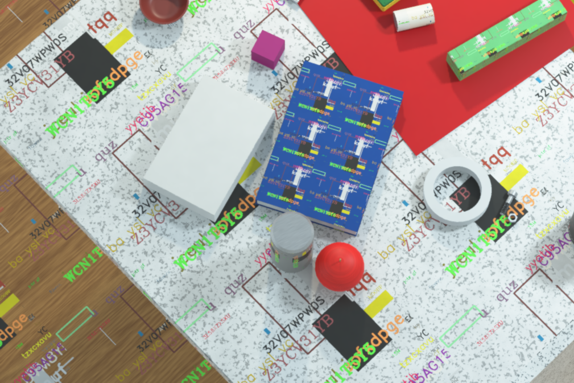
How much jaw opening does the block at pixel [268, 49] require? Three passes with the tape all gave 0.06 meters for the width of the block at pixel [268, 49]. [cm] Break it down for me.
Real size = 6.0 cm (from the question)
Answer: 6.0 cm
